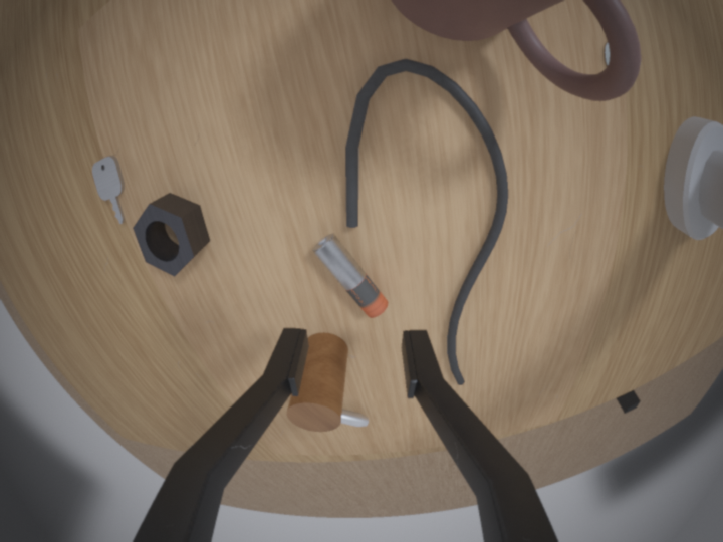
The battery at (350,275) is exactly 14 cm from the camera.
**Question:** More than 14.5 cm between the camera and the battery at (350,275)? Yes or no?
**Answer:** no

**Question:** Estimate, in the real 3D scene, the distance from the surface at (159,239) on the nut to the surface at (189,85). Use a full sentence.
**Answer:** The Euclidean distance from the surface at (159,239) on the nut to the surface at (189,85) measures 8.3 cm.

